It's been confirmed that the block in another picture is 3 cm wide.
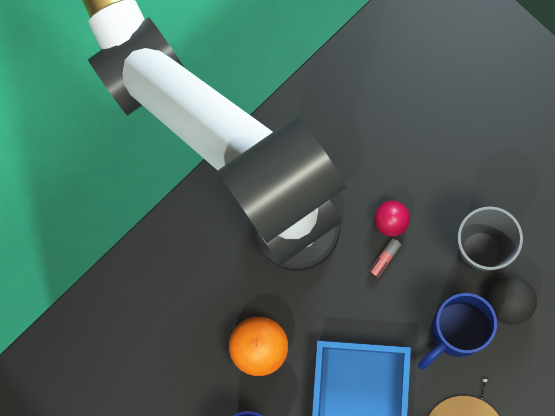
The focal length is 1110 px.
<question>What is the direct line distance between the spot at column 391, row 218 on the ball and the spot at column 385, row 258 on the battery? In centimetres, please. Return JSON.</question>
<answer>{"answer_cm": 5.2}</answer>
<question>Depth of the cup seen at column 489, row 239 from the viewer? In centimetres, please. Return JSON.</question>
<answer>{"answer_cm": 134.5}</answer>
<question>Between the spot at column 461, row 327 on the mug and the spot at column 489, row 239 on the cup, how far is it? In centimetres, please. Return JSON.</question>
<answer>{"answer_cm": 11.2}</answer>
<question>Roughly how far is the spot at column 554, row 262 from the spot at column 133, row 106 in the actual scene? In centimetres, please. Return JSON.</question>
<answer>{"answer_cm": 53.1}</answer>
